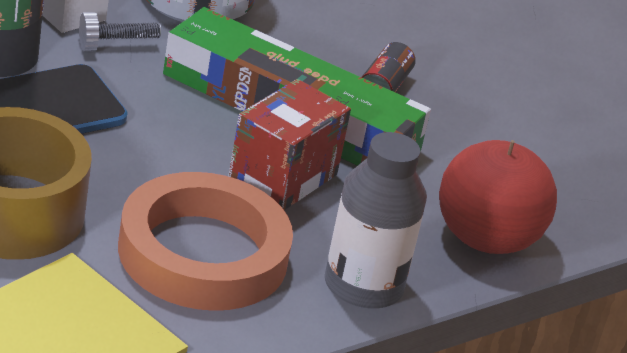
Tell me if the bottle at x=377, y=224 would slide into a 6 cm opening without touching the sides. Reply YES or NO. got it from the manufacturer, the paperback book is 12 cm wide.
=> YES
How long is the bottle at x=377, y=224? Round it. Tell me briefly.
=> Roughly 11 cm at its longest.
